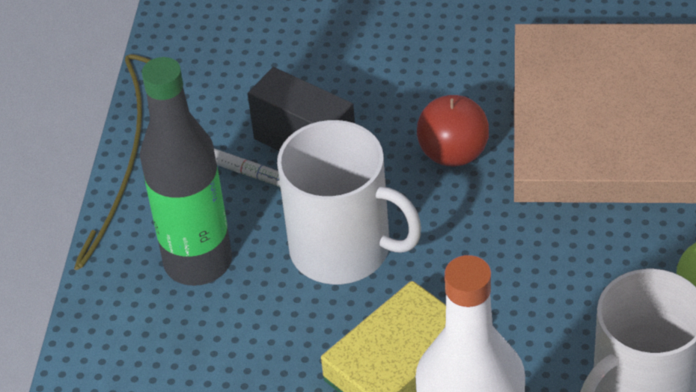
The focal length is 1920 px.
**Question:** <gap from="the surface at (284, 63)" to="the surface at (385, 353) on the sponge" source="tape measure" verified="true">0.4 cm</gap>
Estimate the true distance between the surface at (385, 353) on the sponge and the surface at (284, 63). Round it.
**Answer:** 0.4 cm can't be right. It looks like about 0.4 meters.

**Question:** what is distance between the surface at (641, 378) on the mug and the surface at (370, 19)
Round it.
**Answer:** ~0.5 meters

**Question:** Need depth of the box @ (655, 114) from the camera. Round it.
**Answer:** ~1.7 meters

